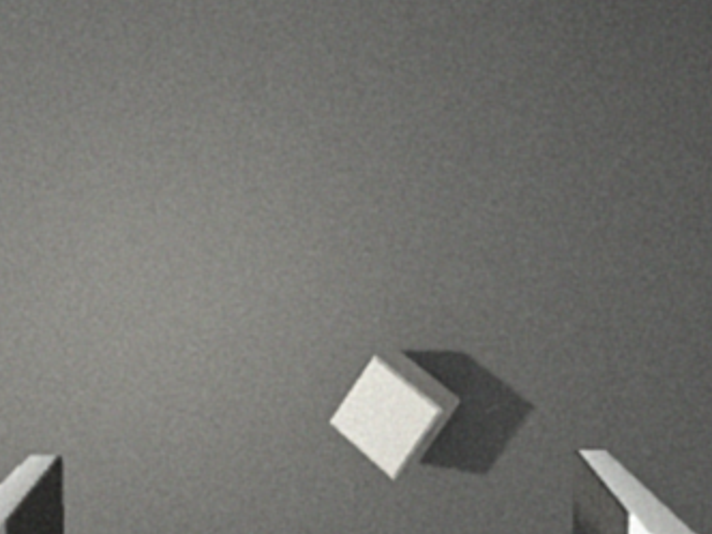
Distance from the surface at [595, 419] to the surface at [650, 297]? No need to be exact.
0.04 m

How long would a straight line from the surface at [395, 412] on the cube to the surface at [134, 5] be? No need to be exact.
0.2 m

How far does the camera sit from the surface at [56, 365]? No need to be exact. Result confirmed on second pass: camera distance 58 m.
Roughly 0.3 m. The 58 m figure must have the wrong number or unit.

